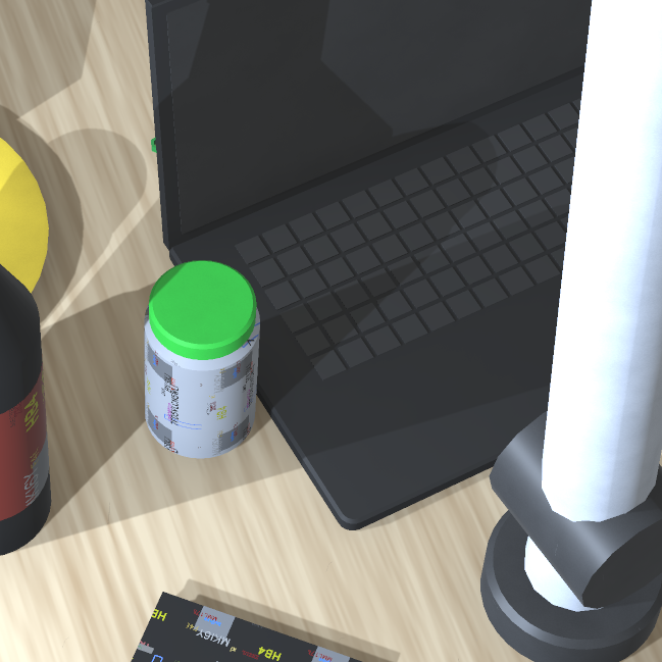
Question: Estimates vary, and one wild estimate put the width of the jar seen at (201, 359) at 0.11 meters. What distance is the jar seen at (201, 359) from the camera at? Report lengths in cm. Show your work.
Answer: Actual span ~ 6.3 cm
Endpoints: (145, 359), (257, 359)
Span in the image = 257 - 145 = 112 px
Focal length ~ 2760 px
Depth = focal length * actual span / span in the image = 2760 * 6.3 / 112 = 155.2 cm
